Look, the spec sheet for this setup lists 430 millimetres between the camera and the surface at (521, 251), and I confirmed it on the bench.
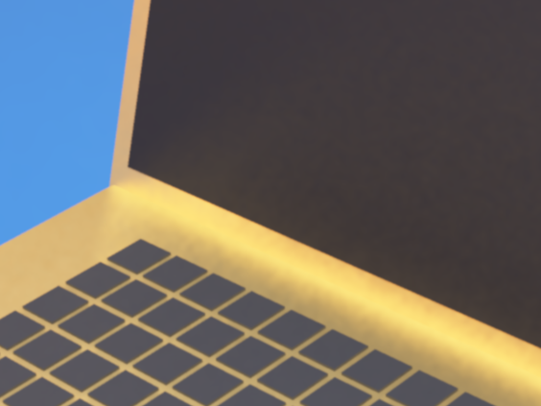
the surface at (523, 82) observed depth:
425 millimetres
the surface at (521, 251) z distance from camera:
430 millimetres
